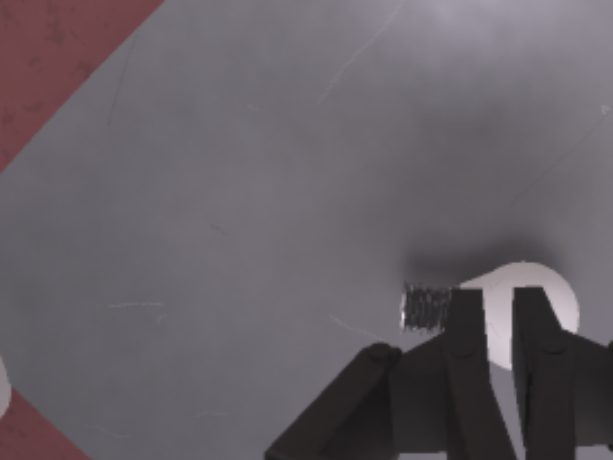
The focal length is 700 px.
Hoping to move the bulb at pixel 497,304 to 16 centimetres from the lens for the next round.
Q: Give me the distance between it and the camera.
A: 19.6 centimetres
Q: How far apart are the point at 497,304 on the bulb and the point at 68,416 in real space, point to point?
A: 19.4 centimetres
